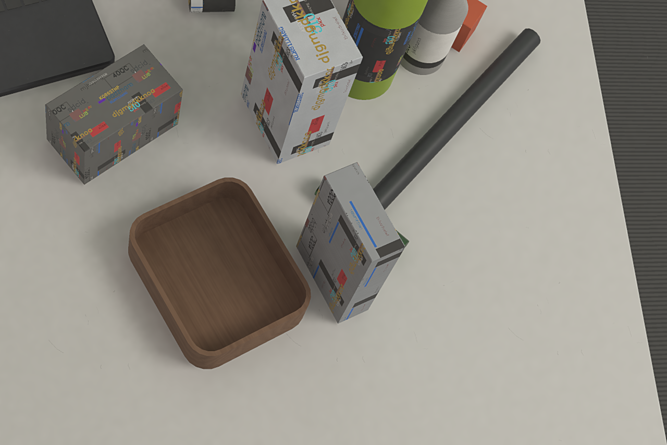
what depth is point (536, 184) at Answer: roughly 1.47 m
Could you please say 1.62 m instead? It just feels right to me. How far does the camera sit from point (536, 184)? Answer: roughly 1.47 m
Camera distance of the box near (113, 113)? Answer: roughly 1.32 m
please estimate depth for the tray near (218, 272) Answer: roughly 1.35 m
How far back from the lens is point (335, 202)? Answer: roughly 1.23 m
